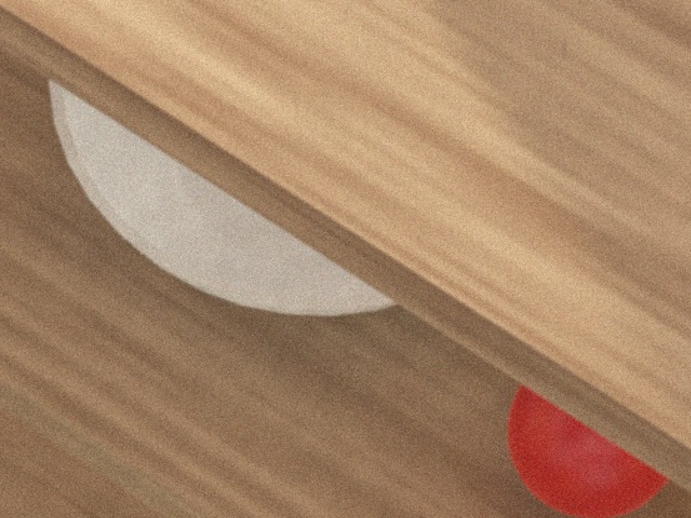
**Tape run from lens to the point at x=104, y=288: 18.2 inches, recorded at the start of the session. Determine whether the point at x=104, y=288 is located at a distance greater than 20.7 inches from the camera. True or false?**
False

